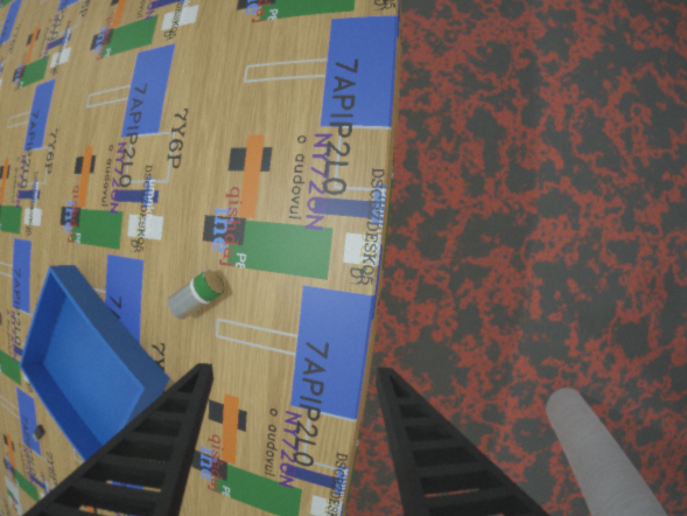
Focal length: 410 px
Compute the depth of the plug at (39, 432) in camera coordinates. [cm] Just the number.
44.9
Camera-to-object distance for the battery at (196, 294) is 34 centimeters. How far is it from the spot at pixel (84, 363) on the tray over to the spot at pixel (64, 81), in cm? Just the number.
39.3
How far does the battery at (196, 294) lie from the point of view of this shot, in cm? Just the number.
34
